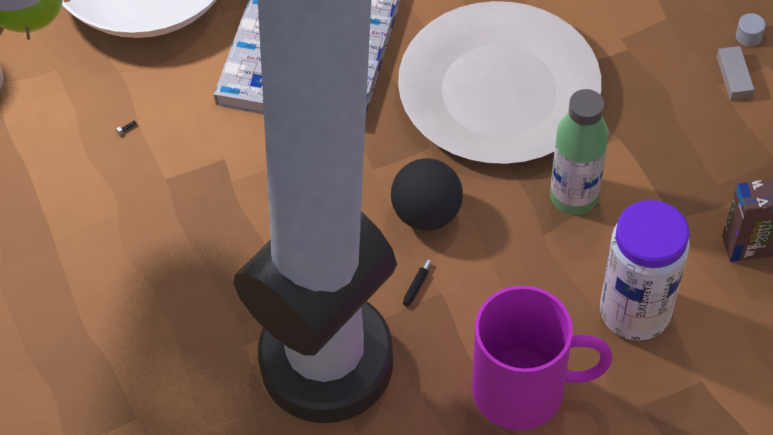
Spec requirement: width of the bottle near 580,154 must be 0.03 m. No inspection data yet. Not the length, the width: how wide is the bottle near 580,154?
0.05 m
